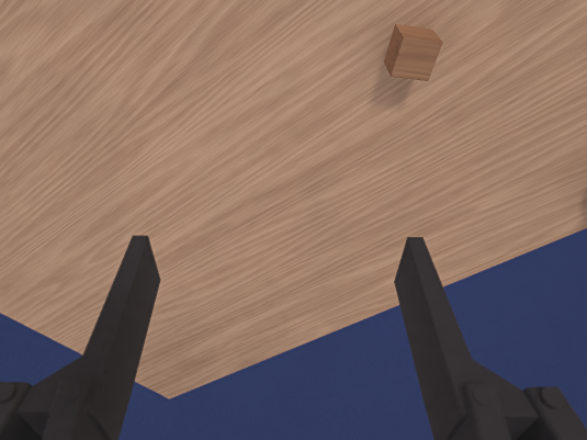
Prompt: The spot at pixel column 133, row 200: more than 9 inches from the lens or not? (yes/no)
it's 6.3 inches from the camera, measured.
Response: no

